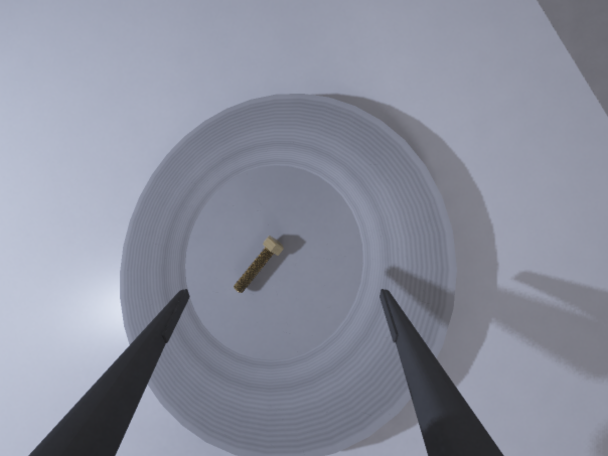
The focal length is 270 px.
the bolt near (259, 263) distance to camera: 17.6 cm
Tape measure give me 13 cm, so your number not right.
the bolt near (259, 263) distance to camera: 13 cm
